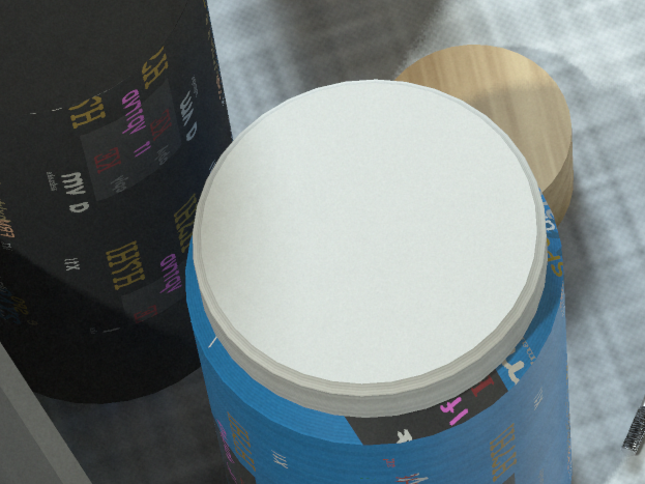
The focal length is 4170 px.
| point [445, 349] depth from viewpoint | 889 millimetres |
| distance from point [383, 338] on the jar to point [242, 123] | 190 millimetres |
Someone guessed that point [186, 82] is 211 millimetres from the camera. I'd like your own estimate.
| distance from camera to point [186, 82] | 933 millimetres |
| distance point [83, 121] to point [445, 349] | 95 millimetres |
